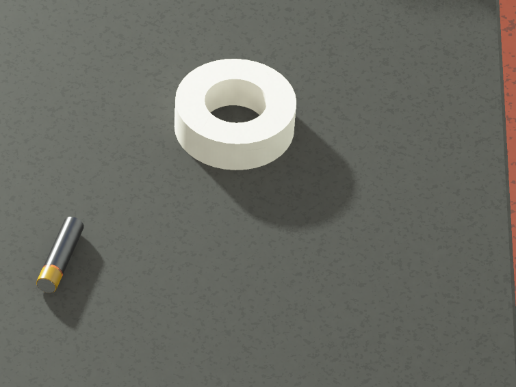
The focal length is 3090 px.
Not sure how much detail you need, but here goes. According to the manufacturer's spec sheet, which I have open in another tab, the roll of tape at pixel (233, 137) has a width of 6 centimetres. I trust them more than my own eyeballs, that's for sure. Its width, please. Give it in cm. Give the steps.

Real size = 6.0 cm (from the question)
There's nothing to calculate: the width is 6.0 cm.
